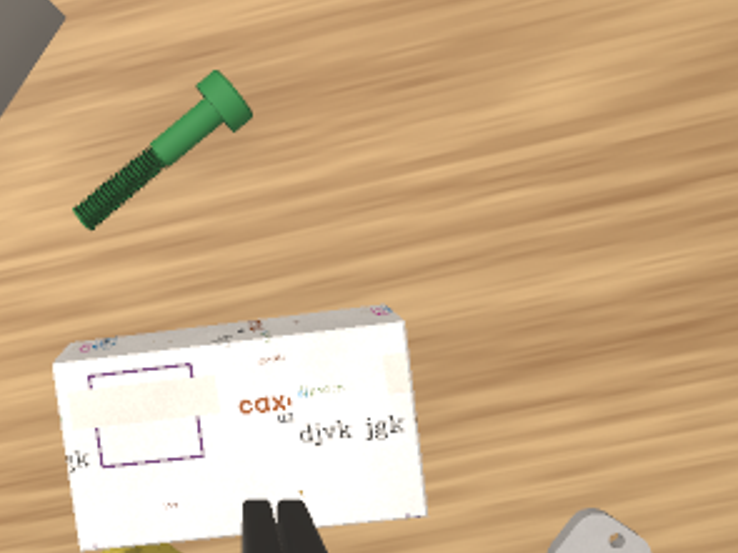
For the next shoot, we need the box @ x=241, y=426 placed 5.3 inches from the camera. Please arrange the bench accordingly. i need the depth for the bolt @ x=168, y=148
It's about 6.6 inches away.
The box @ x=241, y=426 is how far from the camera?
It's roughly 6.7 inches from the lens.
